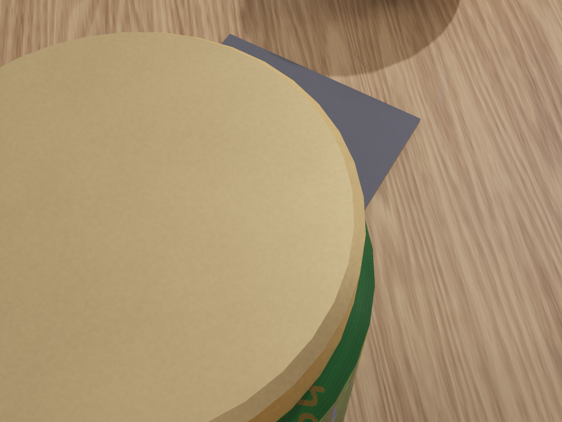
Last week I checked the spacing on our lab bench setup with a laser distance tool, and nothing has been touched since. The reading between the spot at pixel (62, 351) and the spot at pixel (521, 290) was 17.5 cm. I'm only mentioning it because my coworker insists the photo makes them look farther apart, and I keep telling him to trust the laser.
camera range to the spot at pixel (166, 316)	10.6 cm
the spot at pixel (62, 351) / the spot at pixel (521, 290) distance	17.5 cm
